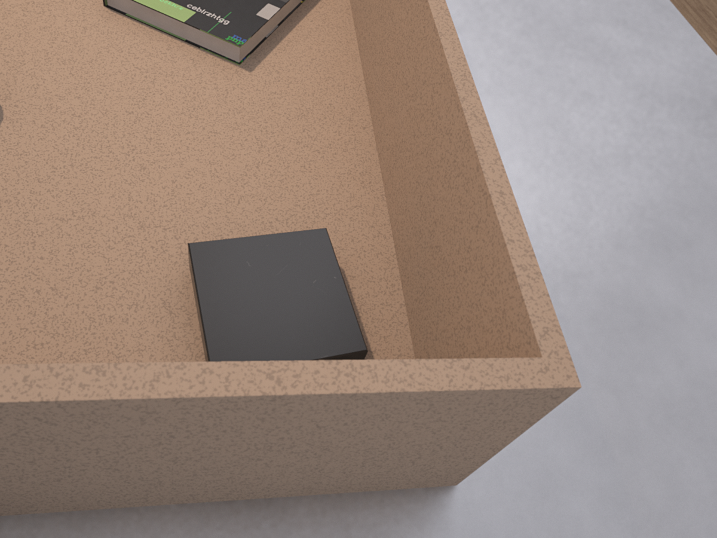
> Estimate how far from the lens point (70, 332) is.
Seen from the camera, point (70, 332) lies at a depth of 28.1 centimeters.
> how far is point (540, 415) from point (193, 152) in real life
From point (193, 152) to point (540, 415) it is 27 centimeters.
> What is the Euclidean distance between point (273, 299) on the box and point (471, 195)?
Measured point to point, point (273, 299) on the box and point (471, 195) are 11.3 centimeters apart.
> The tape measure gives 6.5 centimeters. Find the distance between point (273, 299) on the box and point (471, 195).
The distance from point (273, 299) on the box to point (471, 195) is 6.5 centimeters.
